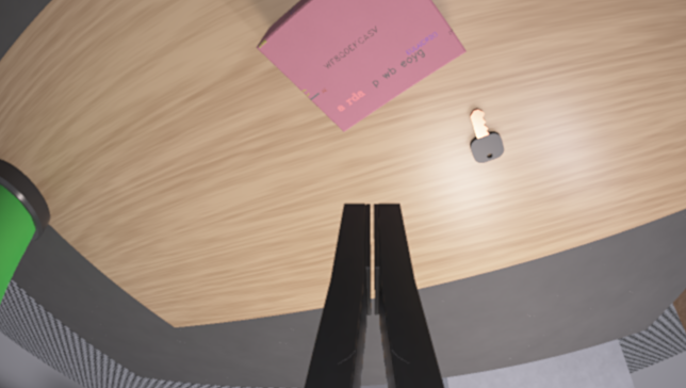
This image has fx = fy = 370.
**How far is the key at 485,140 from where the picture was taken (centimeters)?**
20.7 cm

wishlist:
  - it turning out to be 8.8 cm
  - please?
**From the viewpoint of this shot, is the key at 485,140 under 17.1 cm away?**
no

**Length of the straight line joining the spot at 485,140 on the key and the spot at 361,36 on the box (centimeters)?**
10.7 cm

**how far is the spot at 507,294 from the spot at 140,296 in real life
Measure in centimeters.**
40.2 cm

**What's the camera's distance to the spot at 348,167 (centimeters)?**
22.9 cm

